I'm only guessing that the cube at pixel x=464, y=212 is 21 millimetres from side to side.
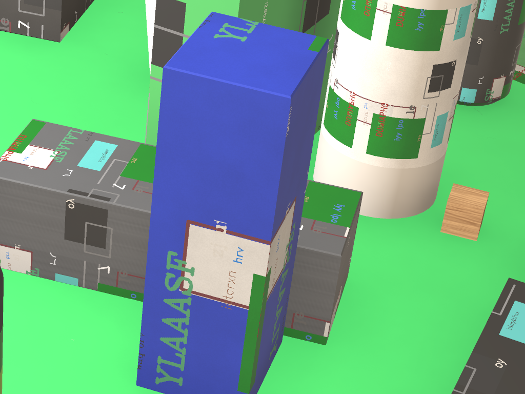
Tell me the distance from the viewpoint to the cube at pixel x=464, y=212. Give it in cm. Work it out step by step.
True size ≈ 2.5 cm
Endpoints: (446, 207), (483, 216)
Size in the image = √((483 - 446)² + (216 - 207)²) = 38 px
Focal length ≈ 1340 px
Depth = focal length × true size / size in the image = 1340 × 2.5 / 38 = 88.2 cm
